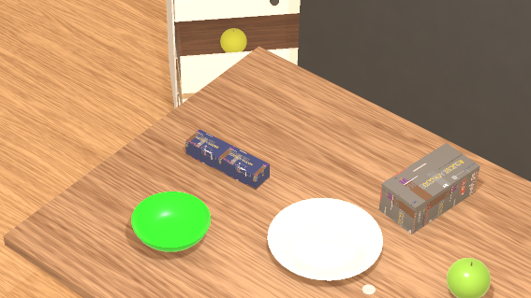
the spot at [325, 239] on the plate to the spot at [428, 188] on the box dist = 0.23 m
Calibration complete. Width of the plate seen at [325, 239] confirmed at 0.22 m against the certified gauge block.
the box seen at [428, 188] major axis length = 0.2 m
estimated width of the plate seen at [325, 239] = 0.22 m
